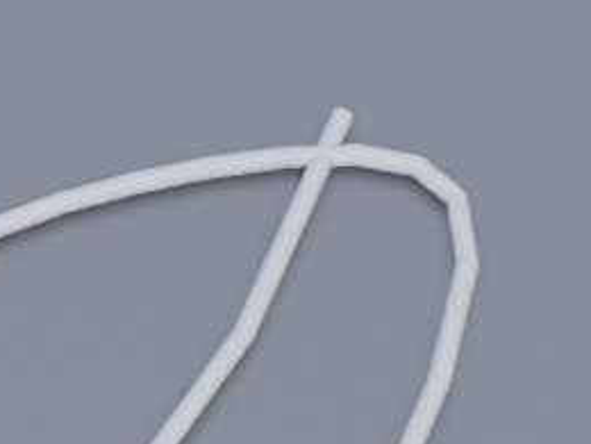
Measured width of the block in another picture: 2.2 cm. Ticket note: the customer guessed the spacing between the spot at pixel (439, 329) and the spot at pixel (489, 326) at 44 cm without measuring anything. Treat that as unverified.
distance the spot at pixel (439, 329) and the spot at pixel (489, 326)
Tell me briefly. 0.8 cm
